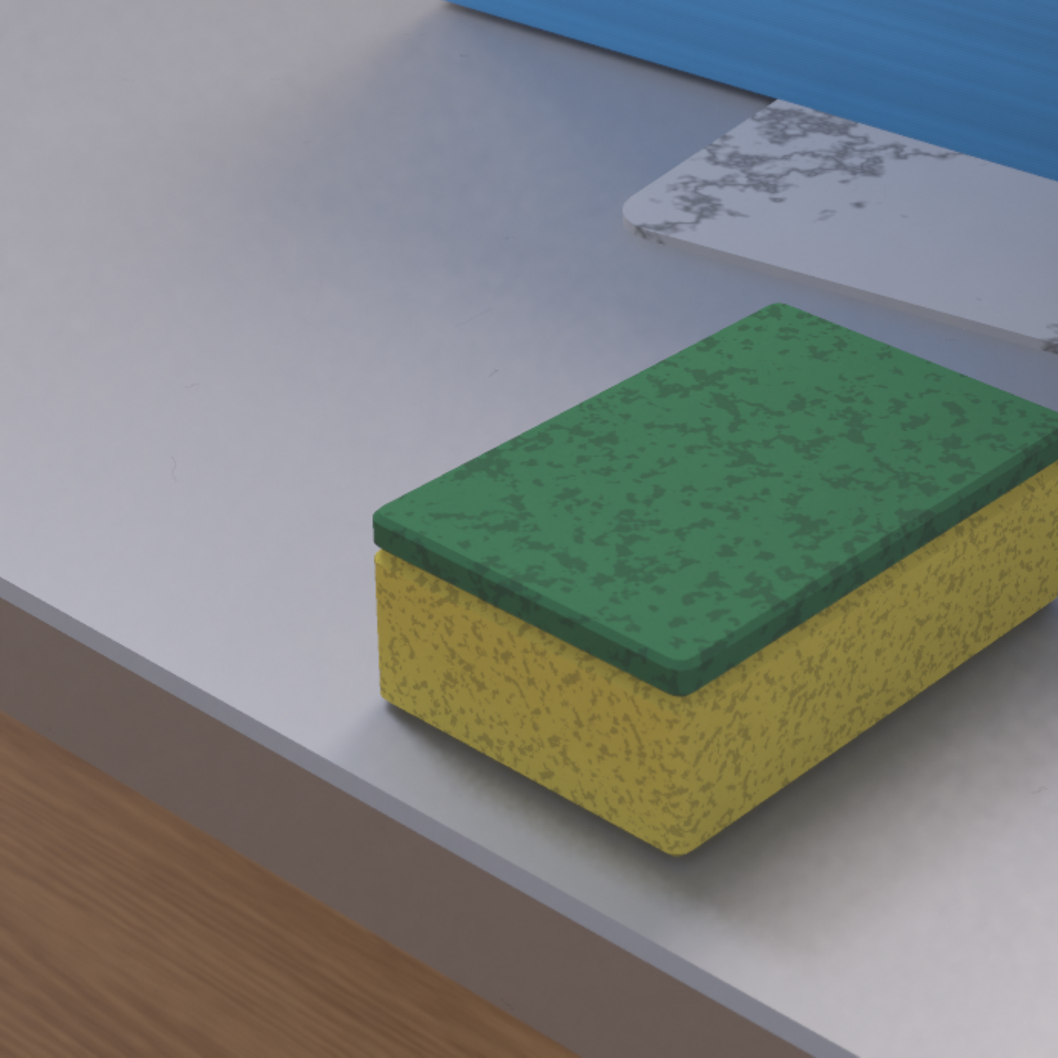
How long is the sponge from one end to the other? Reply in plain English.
Roughly 10.8 cm.
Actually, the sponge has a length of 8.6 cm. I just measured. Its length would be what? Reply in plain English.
It's 8.6 cm.
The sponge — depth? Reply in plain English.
That's 33.6 cm.
